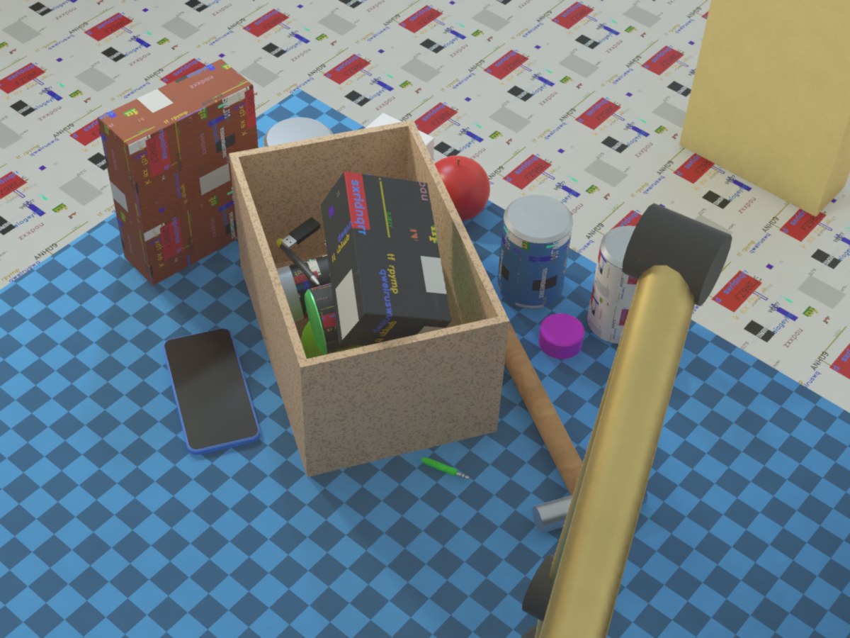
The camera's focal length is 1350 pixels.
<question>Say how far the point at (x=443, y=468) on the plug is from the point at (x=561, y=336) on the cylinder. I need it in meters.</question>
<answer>0.21 m</answer>
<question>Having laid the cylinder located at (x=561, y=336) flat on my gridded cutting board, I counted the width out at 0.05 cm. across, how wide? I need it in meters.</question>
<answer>Roughly 0.05 m. The 0.05 cm figure must have the wrong number or unit.</answer>
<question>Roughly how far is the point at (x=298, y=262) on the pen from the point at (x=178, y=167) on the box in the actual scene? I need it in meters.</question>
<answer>0.16 m</answer>
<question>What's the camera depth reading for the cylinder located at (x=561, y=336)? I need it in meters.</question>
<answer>1.44 m</answer>
